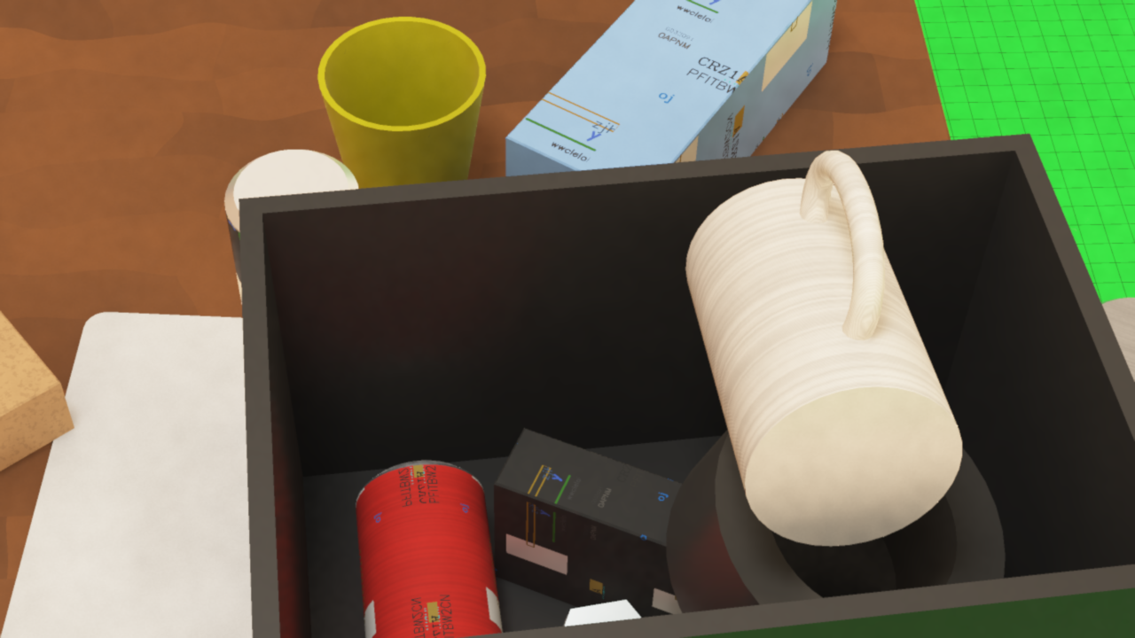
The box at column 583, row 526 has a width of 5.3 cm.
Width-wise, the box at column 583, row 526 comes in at 5.3 cm.
